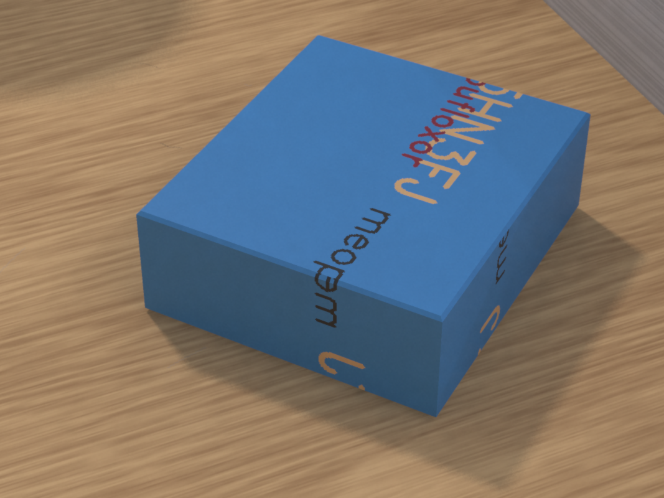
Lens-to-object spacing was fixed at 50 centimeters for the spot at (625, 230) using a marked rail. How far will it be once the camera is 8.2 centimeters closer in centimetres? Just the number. 41.8
